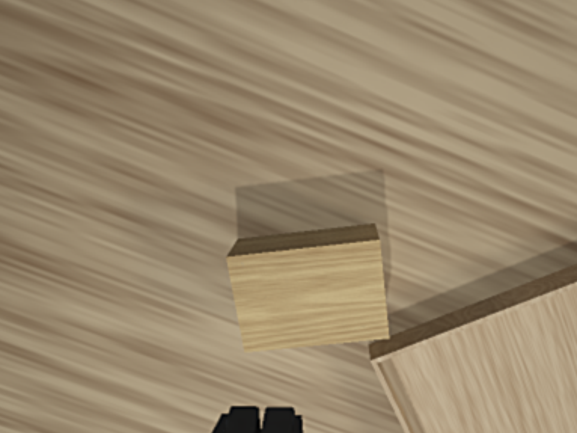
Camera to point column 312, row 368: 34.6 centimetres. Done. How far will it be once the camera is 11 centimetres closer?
23.6 centimetres
